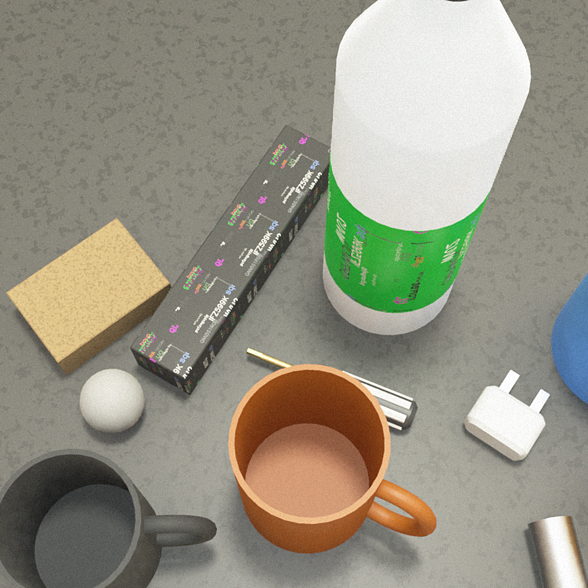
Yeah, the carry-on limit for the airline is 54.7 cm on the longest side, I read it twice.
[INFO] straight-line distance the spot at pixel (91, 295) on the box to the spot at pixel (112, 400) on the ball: 7.7 cm
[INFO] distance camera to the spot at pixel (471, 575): 56.6 cm
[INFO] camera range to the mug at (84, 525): 57.4 cm
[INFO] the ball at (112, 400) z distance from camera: 56.8 cm
